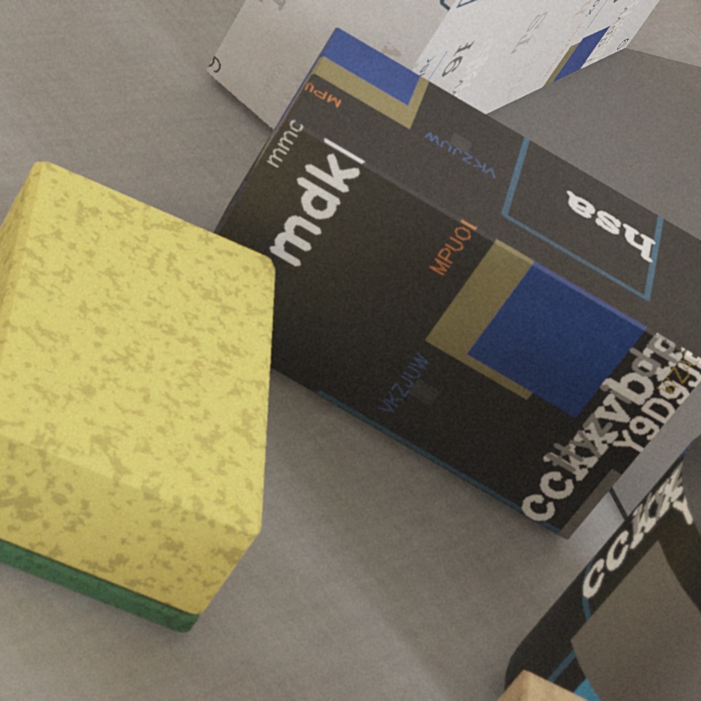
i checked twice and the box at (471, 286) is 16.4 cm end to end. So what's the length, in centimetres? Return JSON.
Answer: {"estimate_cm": 16.4}
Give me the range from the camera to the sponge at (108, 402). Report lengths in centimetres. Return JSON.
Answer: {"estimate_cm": 63.4}
